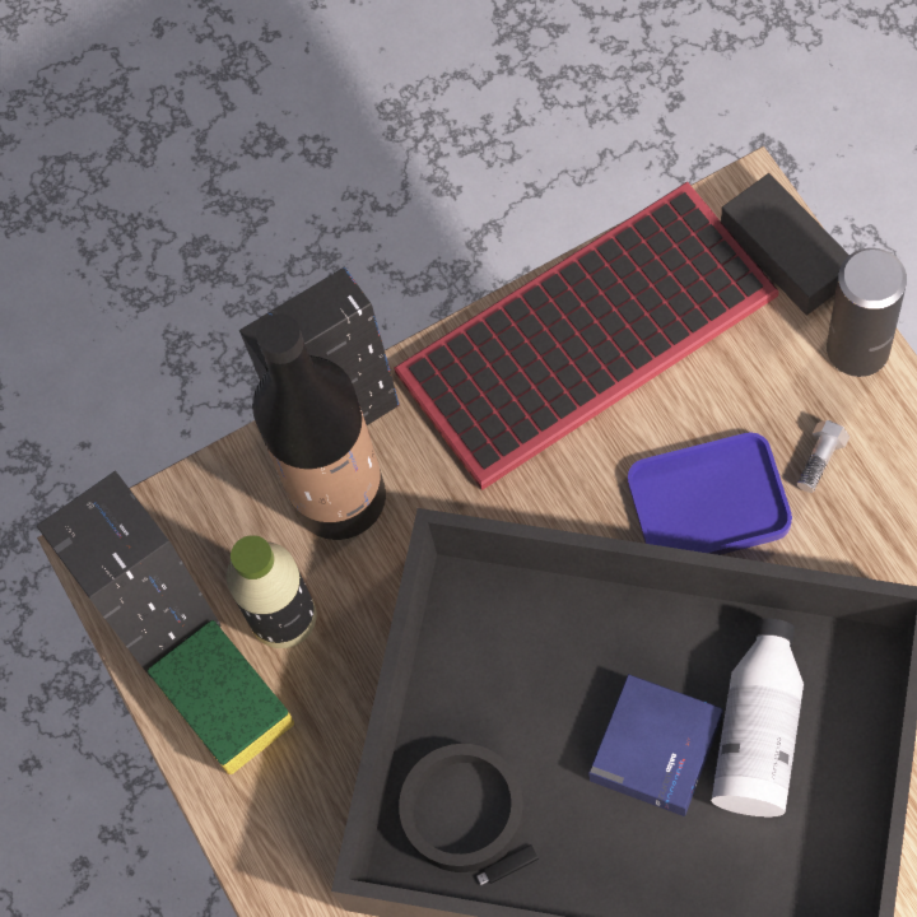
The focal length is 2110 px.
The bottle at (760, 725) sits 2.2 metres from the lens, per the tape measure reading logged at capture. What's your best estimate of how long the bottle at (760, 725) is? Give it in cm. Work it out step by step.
Depth = 220.0 cm (your figure)
Edge pixels: (747, 814), (776, 619)
Span in pixels = sqrt((776 - 747)^2 + (814 - 619)^2) = 197 px
True span = depth * span in pixels / focal length = 220.0 * 197 / 2110 = 20.5 cm
